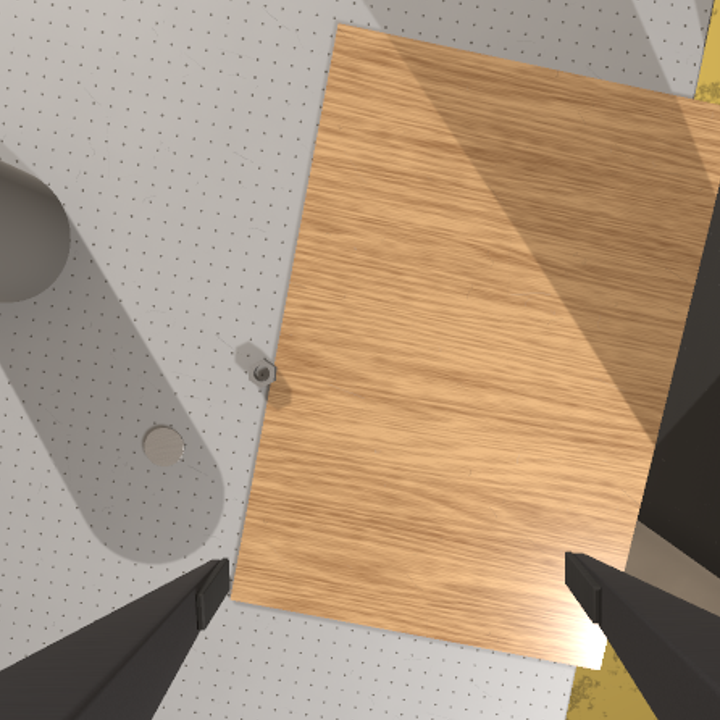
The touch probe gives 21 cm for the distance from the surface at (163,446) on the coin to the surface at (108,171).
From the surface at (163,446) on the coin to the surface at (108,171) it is 21 cm.
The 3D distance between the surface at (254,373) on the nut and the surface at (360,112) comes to 21 cm.
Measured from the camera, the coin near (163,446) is 44 cm away.
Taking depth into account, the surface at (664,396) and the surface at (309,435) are 28 cm apart.
